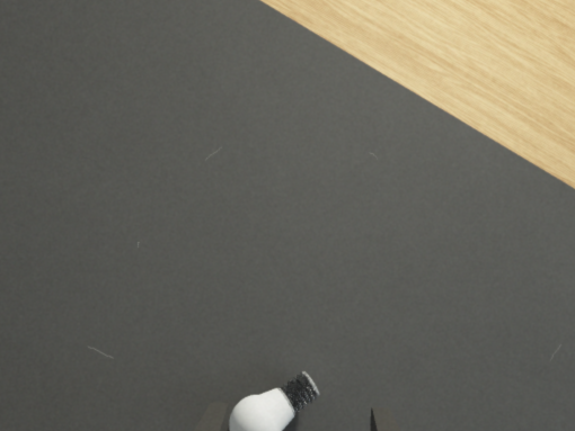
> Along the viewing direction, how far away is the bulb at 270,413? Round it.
~16 cm
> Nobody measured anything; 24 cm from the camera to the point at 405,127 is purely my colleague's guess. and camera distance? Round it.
~23 cm
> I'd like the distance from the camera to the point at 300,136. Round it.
~22 cm
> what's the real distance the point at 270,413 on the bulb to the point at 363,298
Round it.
~6 cm
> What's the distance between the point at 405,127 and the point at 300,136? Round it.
~5 cm
